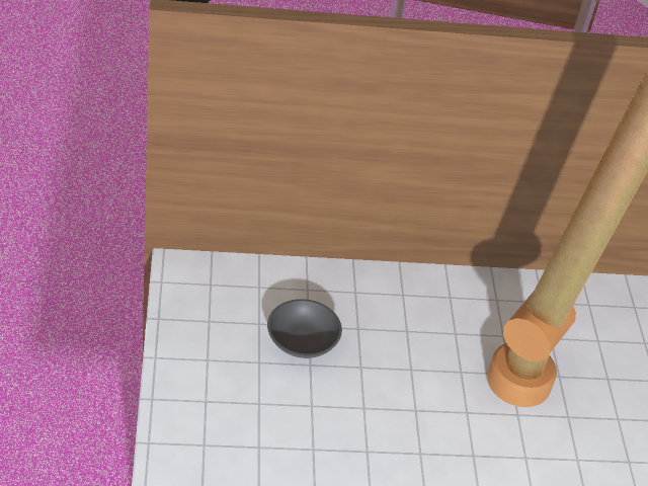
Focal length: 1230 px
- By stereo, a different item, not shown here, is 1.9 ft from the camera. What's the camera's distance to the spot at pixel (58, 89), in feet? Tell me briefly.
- 10.2 ft from the camera.
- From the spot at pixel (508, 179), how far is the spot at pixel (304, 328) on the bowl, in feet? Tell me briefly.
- Roughly 1 ft in a straight line.
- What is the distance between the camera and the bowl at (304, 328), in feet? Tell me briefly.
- Its depth is about 4.8 ft.
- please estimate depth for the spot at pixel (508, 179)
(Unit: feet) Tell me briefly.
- 4.8 ft, roughly.
